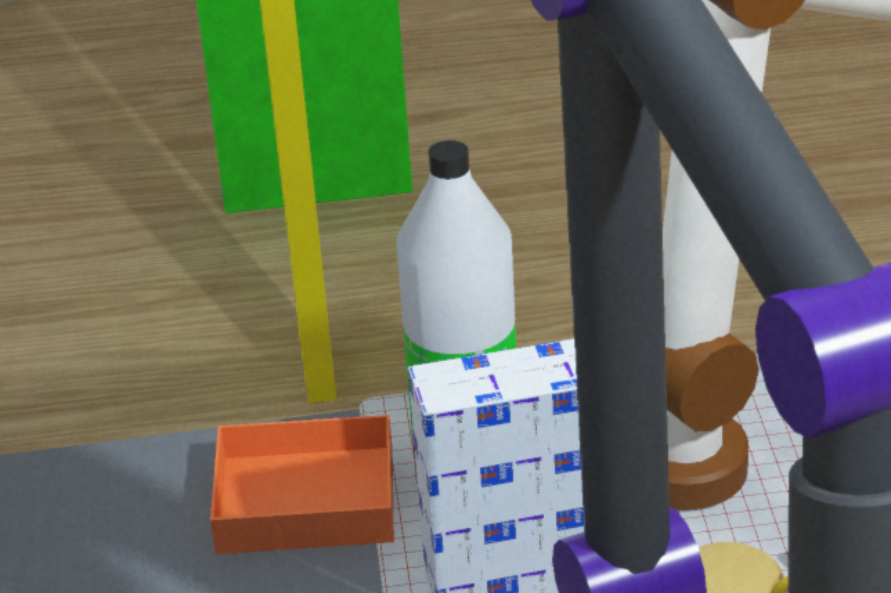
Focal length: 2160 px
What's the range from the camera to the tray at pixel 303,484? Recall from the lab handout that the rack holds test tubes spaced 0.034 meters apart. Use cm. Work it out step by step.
Actual size ≈ 14.6 cm
Endpoints: (214, 490), (392, 478)
Apparent size = √((392 - 214)² + (490 - 478)²) = 178 px
Distance from the camera = focal length × actual size / apparent size = 2160 × 14.6 / 178 = 177.2 cm
